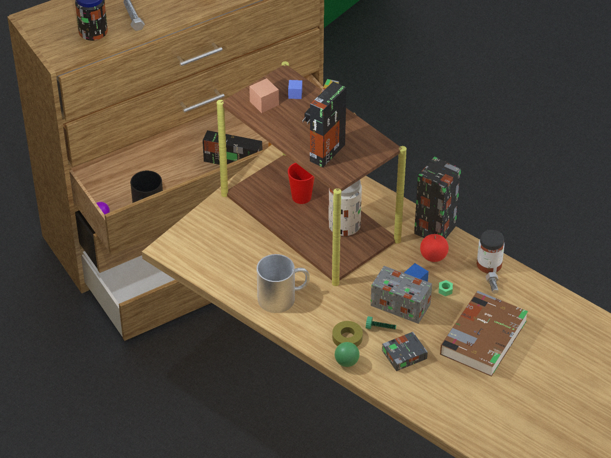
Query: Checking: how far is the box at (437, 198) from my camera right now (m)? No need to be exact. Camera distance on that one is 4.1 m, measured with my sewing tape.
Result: 4.1 m
